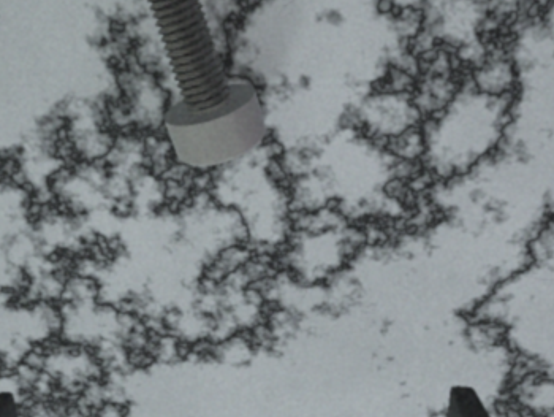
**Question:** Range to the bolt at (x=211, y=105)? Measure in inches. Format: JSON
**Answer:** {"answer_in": 8.9}

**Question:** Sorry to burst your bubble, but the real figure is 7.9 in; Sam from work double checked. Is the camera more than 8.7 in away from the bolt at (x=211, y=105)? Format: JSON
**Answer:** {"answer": false}

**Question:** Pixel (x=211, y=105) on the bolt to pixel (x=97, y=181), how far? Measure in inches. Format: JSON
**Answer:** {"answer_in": 2.2}

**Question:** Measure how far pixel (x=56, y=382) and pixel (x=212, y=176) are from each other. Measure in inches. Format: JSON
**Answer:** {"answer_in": 4.2}

